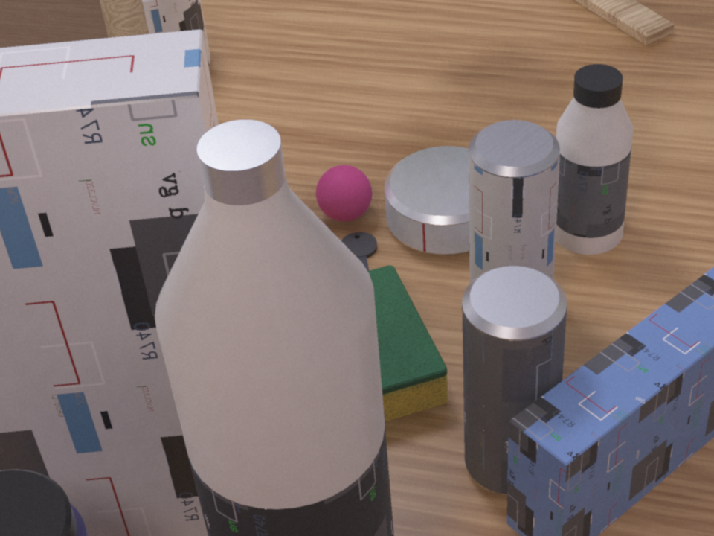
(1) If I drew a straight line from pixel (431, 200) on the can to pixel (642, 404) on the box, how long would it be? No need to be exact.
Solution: 0.26 m
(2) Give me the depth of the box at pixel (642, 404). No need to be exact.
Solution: 0.64 m
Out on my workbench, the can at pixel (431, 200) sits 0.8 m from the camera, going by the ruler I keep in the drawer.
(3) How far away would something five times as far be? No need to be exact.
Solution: 4 m
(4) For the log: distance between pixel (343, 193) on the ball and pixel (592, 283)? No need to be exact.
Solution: 0.17 m
